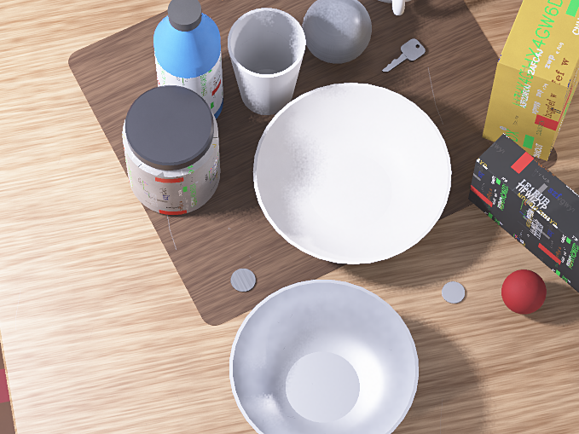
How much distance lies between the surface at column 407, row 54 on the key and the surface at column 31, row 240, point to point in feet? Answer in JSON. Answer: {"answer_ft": 1.3}
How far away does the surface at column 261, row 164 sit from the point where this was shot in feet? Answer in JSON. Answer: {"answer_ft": 6.8}
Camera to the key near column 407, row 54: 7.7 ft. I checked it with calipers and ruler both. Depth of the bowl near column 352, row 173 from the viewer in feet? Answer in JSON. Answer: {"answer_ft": 7.5}
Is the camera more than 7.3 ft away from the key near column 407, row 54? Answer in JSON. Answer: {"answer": true}
